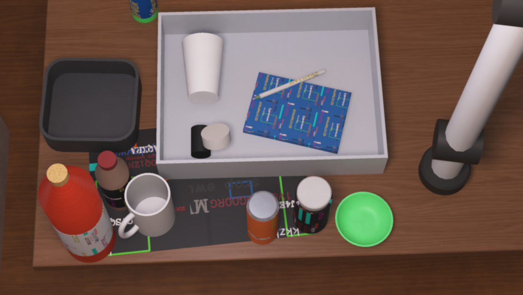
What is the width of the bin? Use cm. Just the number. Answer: 18
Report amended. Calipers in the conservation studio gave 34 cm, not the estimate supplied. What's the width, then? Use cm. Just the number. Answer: 34
